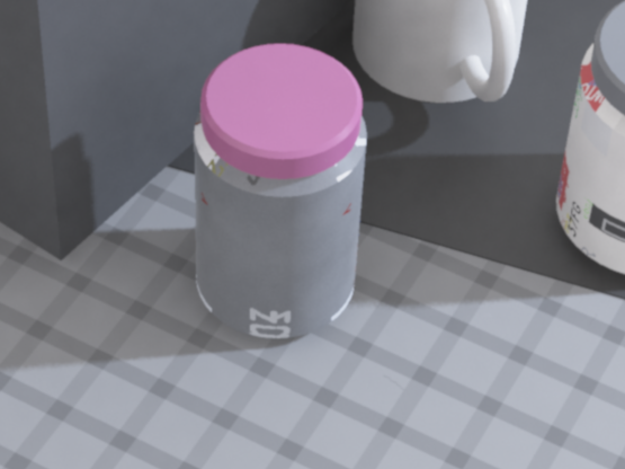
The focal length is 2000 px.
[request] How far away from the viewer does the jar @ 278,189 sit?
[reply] Close to 75.2 centimetres.
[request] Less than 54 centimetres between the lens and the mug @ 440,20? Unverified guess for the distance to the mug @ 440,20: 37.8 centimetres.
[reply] no
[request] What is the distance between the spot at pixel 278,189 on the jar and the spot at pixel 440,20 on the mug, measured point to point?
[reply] I get 16.4 centimetres.
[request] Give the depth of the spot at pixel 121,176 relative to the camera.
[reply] It's about 85.4 centimetres away.
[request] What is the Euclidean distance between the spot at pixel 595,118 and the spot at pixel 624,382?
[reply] About 10.9 centimetres apart.
